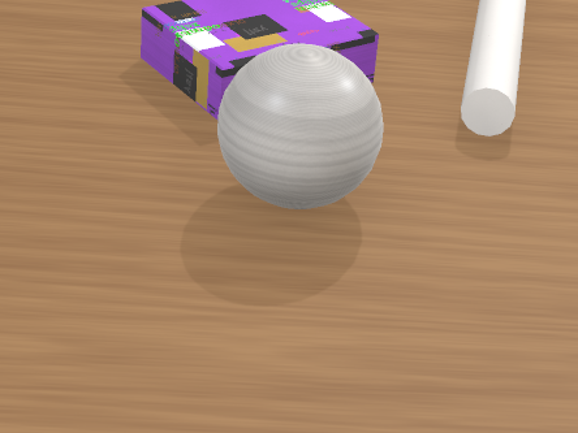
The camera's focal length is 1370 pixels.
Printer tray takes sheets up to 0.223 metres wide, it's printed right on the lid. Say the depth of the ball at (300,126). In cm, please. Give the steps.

Real size ≈ 6.4 cm
Edge pixels: (218, 126), (382, 126)
Size in the image = 382 − 218 = 164 px
Distance = focal length × real size ÷ size in the image = 1370 × 6.4 ÷ 164 = 53.5 cm
